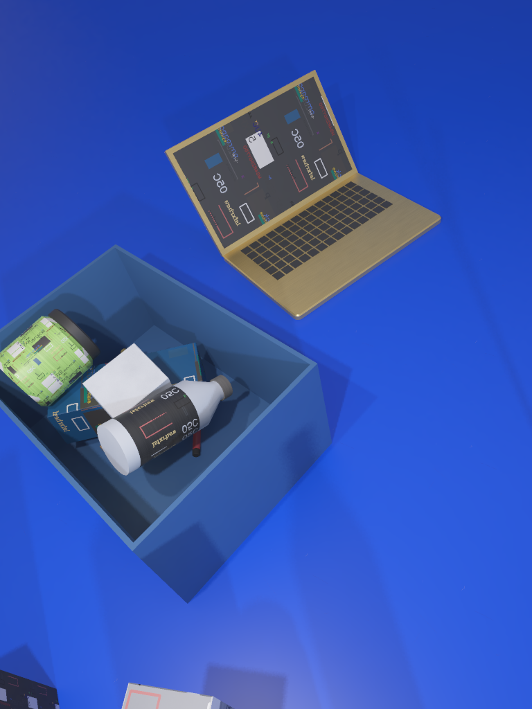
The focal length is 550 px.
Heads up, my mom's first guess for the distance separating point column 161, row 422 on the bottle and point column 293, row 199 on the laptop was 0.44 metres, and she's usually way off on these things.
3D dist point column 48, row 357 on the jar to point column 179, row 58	1.28 metres
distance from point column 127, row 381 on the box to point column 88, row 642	0.29 metres
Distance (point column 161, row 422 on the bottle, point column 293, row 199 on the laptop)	0.57 metres
